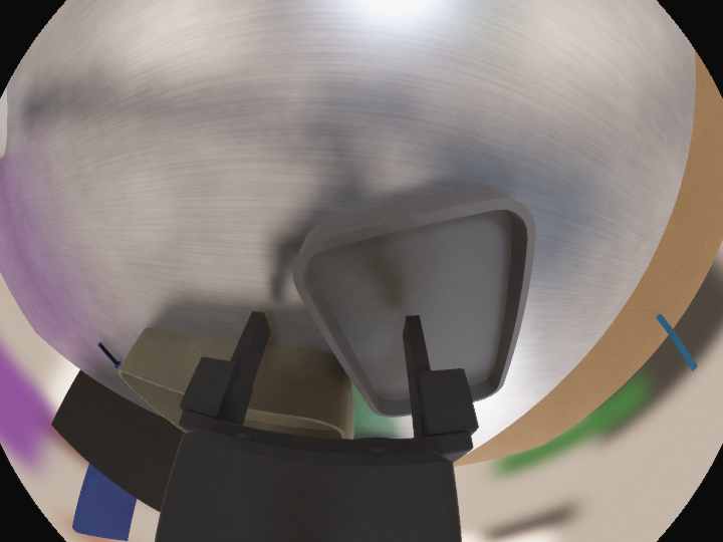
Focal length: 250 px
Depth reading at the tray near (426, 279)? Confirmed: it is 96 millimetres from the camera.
96 millimetres.
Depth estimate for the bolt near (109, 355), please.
Around 165 millimetres.
